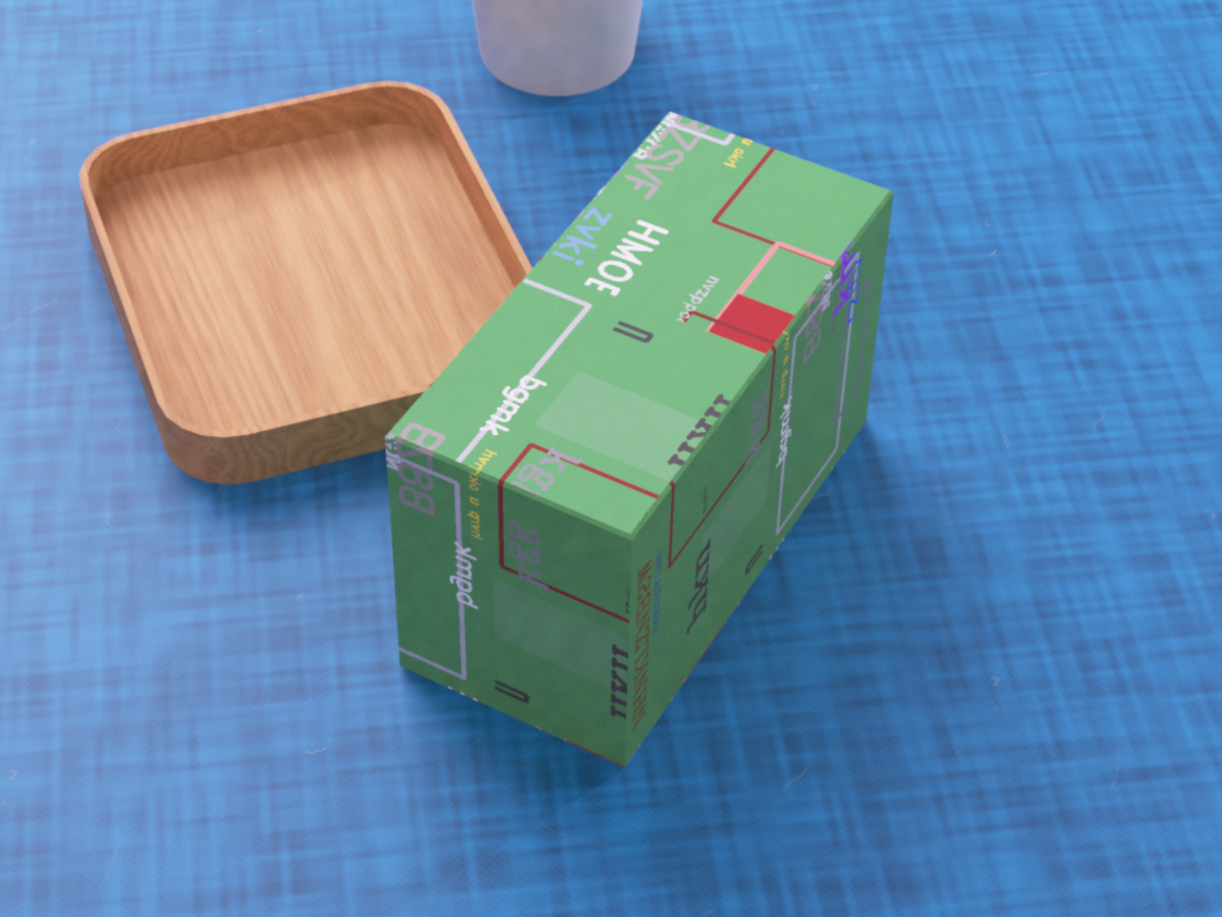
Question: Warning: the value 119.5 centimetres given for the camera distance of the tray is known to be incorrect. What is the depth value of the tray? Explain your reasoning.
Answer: Physical span ≈ 10.6 cm
Endpoints: (122, 324), (510, 227)
Apparent span = sqrt((510 - 122)^2 + (324 - 227)^2) = 400 px
Focal length ≈ 2630 px
Depth = focal length * physical span / apparent span = 2630 * 10.6 / 400 = 69.7 cm
